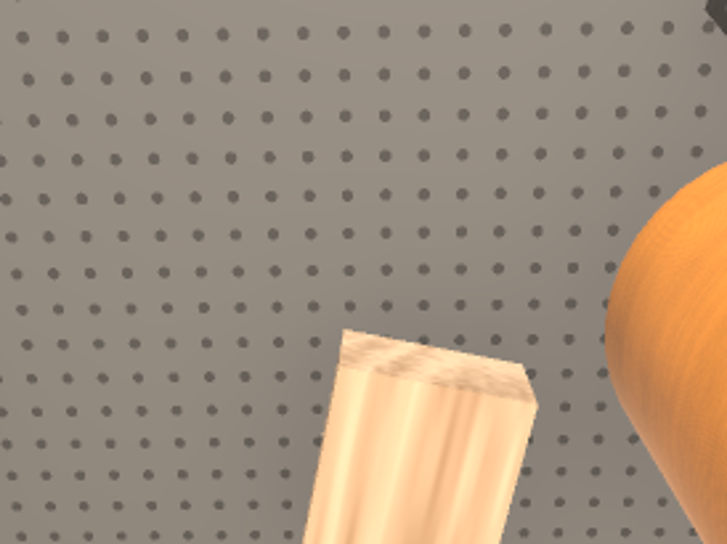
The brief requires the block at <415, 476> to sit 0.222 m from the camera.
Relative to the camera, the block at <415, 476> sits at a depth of 0.217 m.
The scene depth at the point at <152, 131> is 0.228 m.
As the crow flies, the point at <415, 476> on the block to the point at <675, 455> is 0.061 m.
